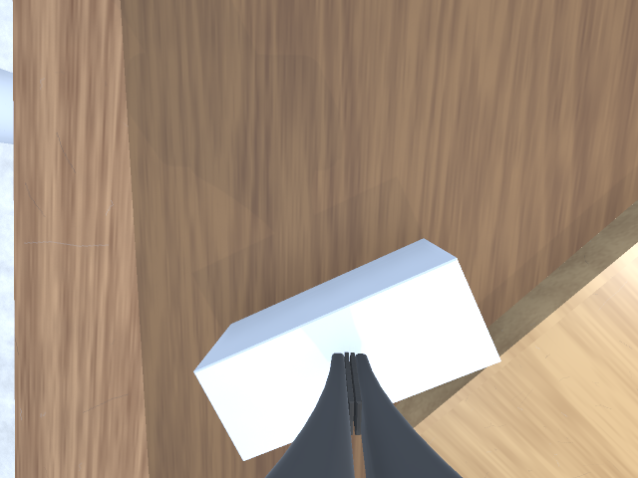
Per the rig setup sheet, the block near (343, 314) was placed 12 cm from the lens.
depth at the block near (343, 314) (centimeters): 12
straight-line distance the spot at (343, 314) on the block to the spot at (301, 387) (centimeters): 3.3
